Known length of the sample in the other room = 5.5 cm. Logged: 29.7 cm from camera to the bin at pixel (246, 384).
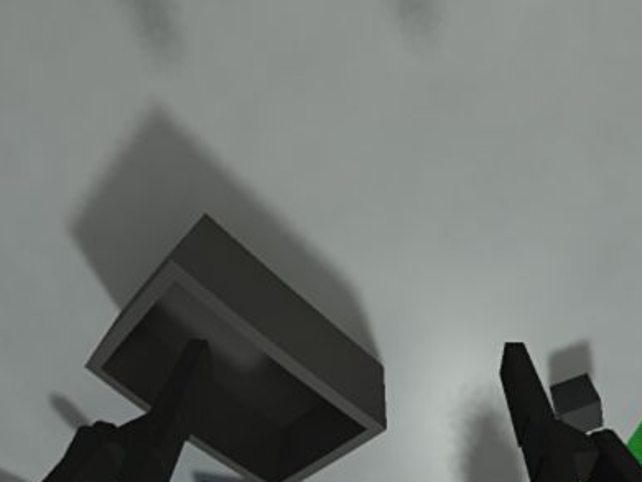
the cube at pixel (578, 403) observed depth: 26.1 cm
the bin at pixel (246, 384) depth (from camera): 29.7 cm
